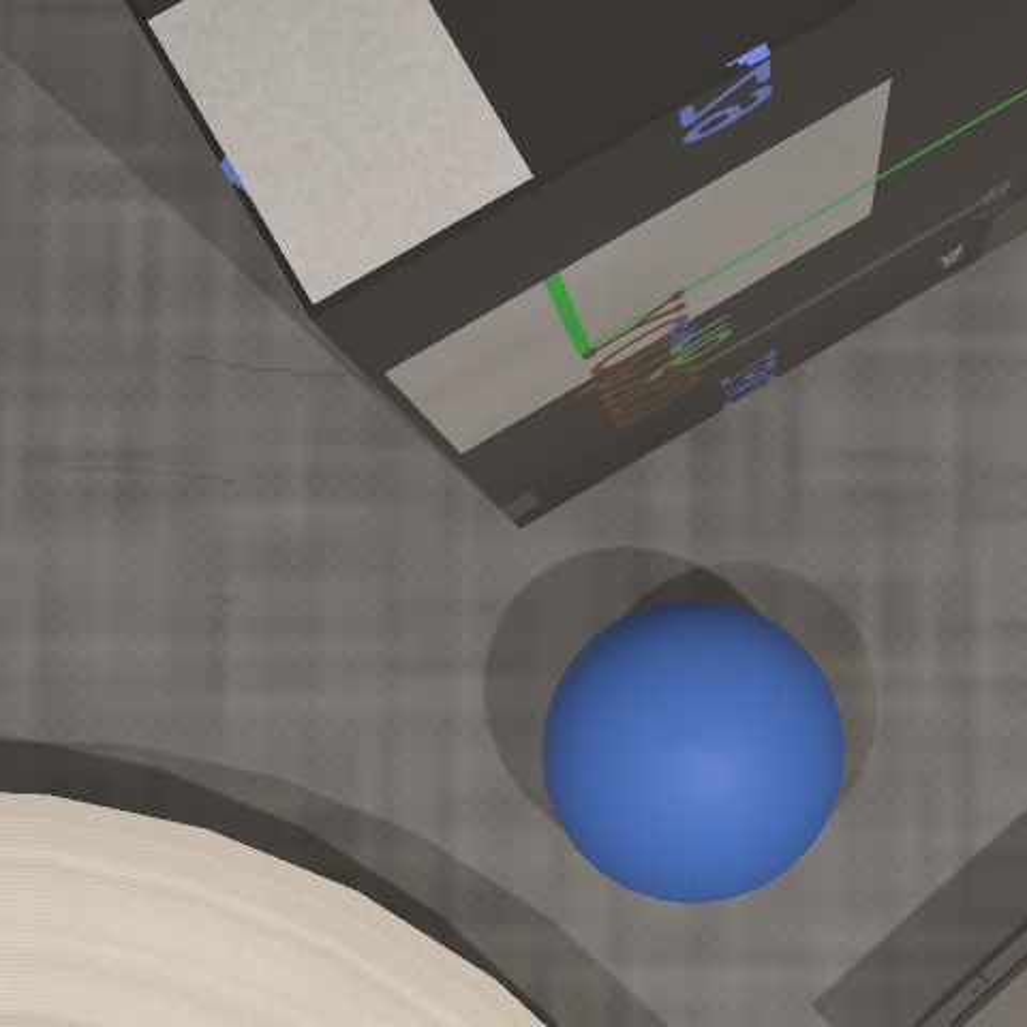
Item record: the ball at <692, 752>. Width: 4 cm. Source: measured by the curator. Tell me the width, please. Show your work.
True span ≈ 4.0 cm, as given
There's nothing to calculate: the width is 4.0 cm.
